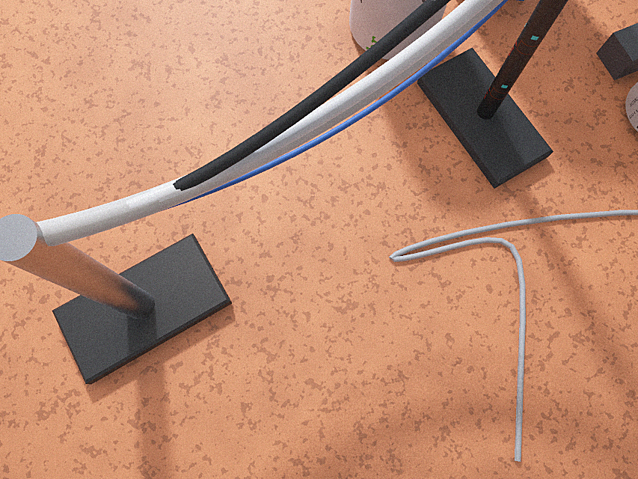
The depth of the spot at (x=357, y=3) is 43.9 cm.
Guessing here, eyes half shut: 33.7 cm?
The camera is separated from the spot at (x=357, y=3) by 43.9 cm.
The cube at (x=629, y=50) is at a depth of 45.3 cm.
